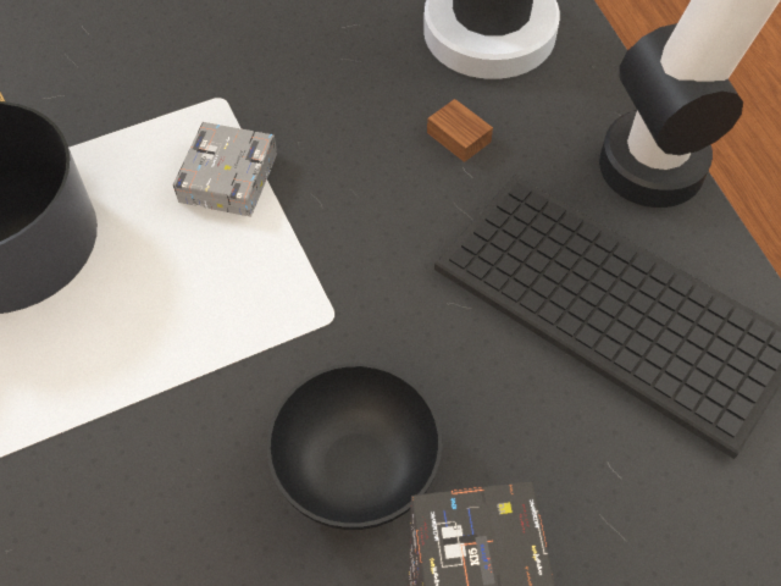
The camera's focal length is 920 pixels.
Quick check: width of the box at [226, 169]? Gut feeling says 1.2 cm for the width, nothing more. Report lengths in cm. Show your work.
Distance from the camera ≈ 88.2 cm
Edges: (185, 160), (266, 176)
Size in the image = √((266 − 185)² + (176 − 160)²) = 83 px
Actual size = distance from the camera × size in the image / focal length = 88.2 × 83 / 920 = 8.0 cm
